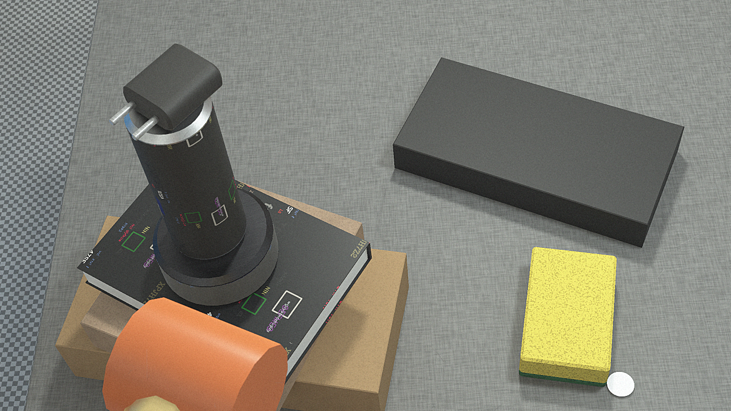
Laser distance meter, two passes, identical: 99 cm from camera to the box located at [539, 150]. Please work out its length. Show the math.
Depth ≈ 99.0 cm (given)
Edge pixels: (414, 106), (663, 187)
Size in pixels = √((663 - 414)² + (187 - 106)²) = 262 px
Focal length ≈ 1050 px
True size = depth × size in pixels / focal length = 99.0 × 262 / 1050 = 24.7 cm
